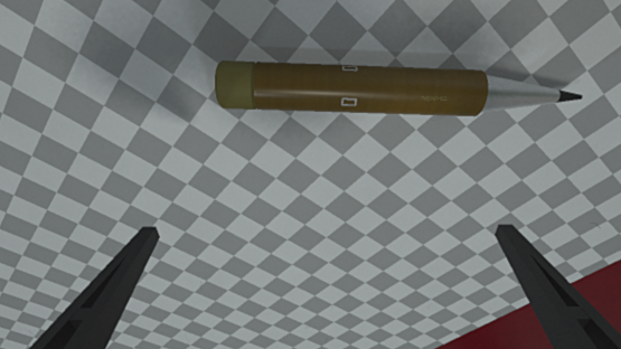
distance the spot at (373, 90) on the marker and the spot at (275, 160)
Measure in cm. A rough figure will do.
About 6 cm.

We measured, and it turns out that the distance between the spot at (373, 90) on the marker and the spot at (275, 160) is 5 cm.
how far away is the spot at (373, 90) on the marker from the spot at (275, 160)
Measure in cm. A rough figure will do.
5 cm.

